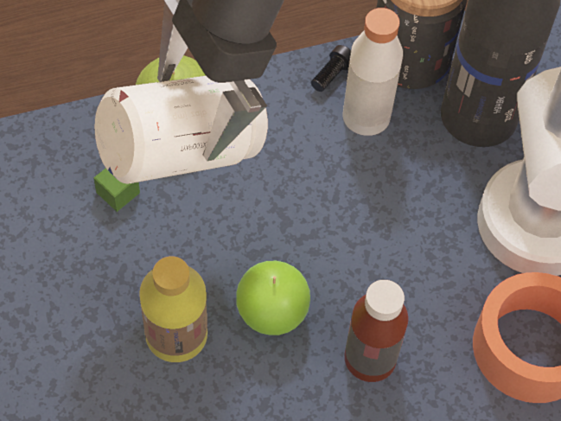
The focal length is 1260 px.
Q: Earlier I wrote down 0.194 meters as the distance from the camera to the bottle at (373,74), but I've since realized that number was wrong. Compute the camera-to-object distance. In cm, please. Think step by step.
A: True size ≈ 4.5 cm
Opposite edges: (349, 67), (397, 76)
Apparent size = √((397 - 349)² + (76 - 67)²) = 49 px
Distance from the camera = focal length · true size / apparent size = 1260 · 4.5 / 49 = 115.7 cm
